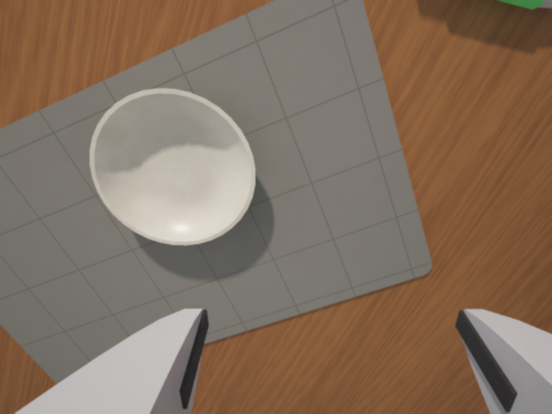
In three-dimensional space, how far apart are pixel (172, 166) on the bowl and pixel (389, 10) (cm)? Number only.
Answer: 17.9
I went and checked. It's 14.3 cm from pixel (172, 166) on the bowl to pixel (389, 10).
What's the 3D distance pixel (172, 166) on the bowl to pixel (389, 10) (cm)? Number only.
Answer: 14.3
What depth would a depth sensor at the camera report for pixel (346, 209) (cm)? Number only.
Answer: 22.3
